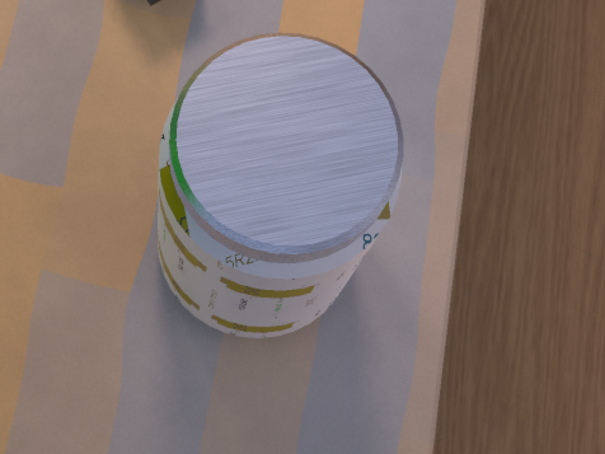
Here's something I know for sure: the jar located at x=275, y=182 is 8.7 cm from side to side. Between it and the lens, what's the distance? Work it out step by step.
Actual size = 8.7 cm (as stated)
Edge pixels: (159, 185), (399, 185)
Size in the image = 399 - 159 = 240 px
Focal length ~ 1260 px
Distance from the camera = focal length * actual size / size in the image = 1260 * 8.7 / 240 = 45.7 cm
